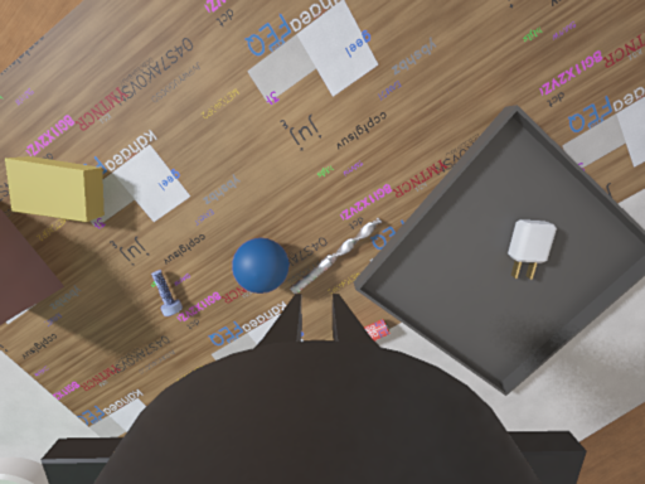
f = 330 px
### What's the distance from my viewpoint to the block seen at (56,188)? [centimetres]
approx. 23.2 cm

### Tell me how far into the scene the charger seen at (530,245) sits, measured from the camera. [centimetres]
approx. 25.2 cm

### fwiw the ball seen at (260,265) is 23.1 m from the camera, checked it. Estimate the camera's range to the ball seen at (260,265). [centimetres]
I think there's been a mix-up: it looks like 23.1 cm, not 23.1 m.

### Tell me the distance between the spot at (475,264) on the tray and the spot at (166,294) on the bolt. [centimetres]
approx. 25.8 cm

